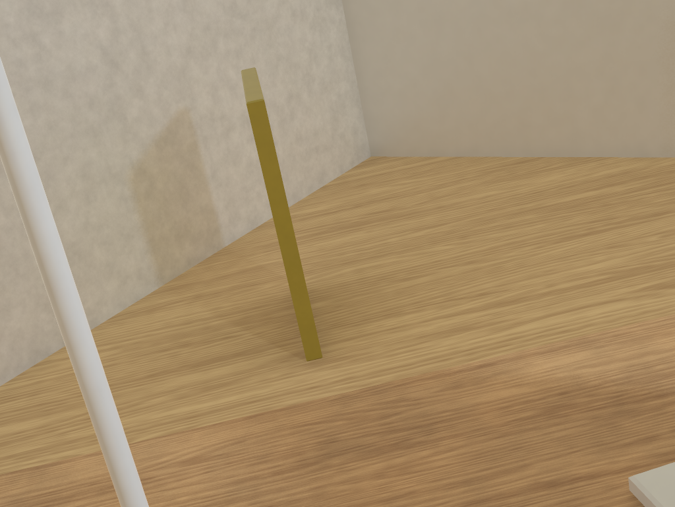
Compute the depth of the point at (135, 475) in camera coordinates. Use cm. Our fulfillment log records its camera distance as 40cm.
40 centimeters
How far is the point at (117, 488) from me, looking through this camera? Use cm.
39.9 centimeters
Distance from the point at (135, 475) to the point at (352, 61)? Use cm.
518.4 centimeters
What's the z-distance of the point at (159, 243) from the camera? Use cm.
426.5 centimeters
